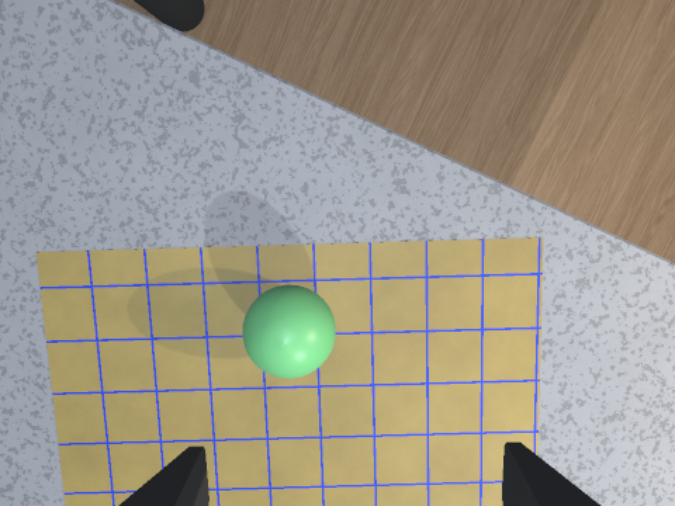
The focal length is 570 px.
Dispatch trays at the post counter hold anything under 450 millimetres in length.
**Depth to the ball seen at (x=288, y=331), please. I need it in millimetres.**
355 millimetres

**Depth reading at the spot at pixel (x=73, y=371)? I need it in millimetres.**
428 millimetres

